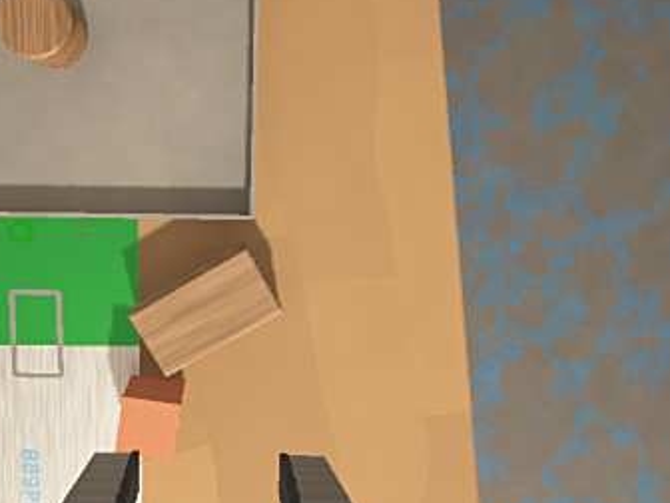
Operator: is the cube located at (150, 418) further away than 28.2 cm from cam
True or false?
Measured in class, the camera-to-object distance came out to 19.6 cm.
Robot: False.
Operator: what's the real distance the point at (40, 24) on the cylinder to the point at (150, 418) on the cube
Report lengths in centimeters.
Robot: 13
